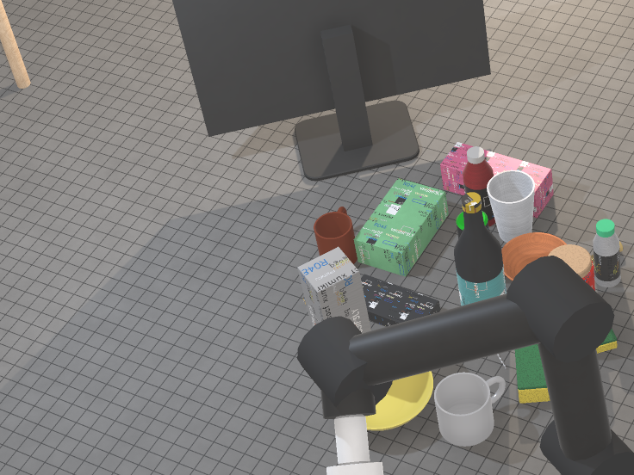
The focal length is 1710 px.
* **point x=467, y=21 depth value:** 3.07m
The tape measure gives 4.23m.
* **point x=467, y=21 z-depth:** 4.23m
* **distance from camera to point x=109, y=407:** 3.95m
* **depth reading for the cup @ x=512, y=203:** 3.99m
